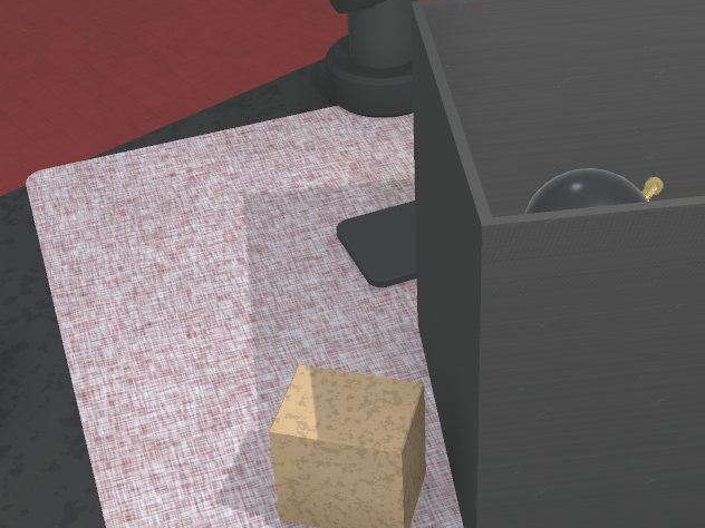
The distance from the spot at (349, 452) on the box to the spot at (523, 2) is 24.8 centimeters.
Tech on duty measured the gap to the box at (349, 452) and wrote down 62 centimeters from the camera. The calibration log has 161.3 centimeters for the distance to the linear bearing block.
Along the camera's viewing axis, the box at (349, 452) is 62 centimeters out.
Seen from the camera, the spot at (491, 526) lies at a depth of 60.7 centimeters.
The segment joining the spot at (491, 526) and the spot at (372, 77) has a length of 45 centimeters.
